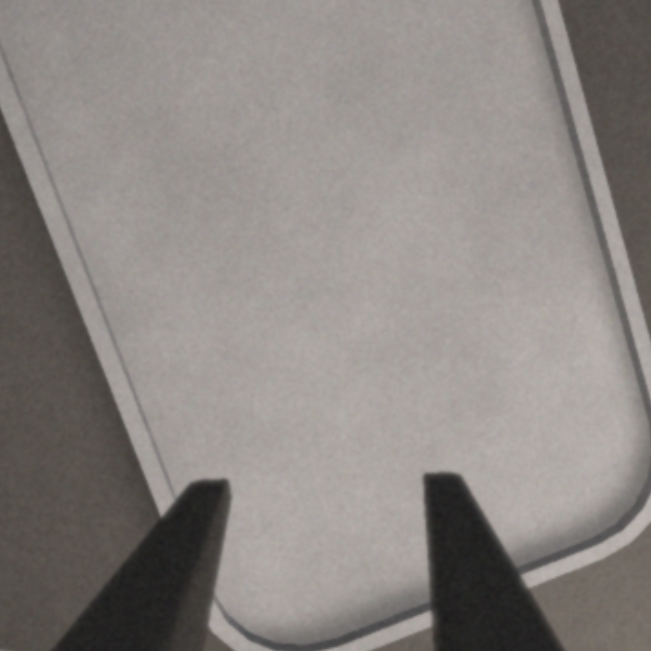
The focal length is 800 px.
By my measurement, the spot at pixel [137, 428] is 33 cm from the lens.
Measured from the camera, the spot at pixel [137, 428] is 33 cm away.
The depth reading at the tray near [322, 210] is 33.9 cm.
